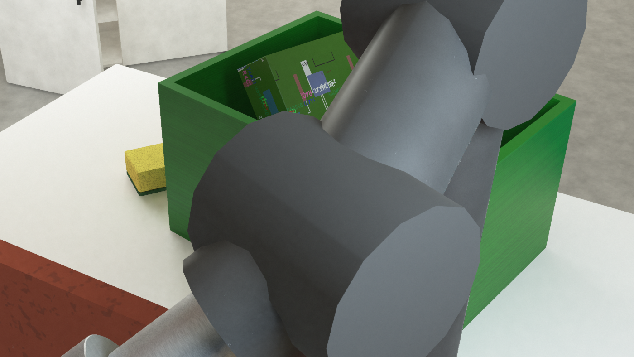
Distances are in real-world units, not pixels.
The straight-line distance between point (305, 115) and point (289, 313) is 12.8 centimeters.
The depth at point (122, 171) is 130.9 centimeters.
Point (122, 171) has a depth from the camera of 130.9 centimeters.
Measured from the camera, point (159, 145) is 129.6 centimeters away.
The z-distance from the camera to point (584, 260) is 115.9 centimeters.
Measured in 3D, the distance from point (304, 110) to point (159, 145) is 30.4 centimeters.
